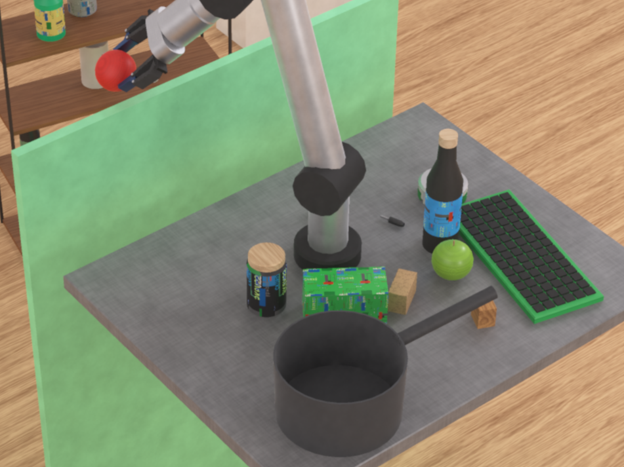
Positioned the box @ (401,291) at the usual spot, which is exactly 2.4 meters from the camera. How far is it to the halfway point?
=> 1.2 meters
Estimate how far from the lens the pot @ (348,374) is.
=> 2.33 meters
